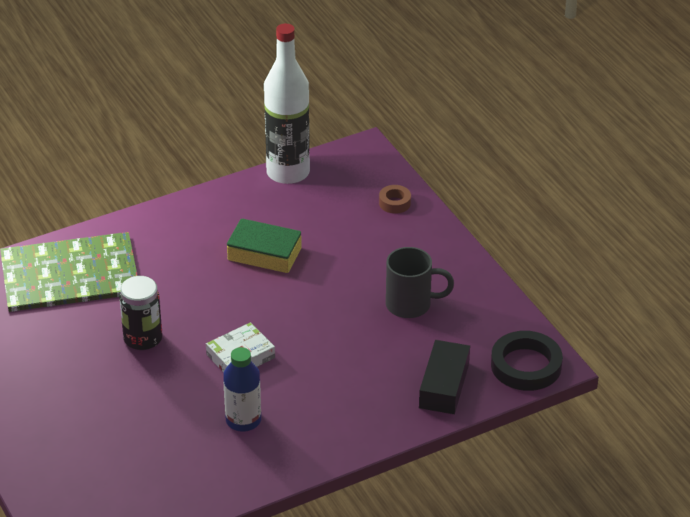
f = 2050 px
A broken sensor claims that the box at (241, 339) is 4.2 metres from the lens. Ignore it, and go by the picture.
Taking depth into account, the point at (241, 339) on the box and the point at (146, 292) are 0.17 metres apart.
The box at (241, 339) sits 3.24 metres from the camera.
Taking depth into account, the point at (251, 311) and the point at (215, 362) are 0.13 metres apart.
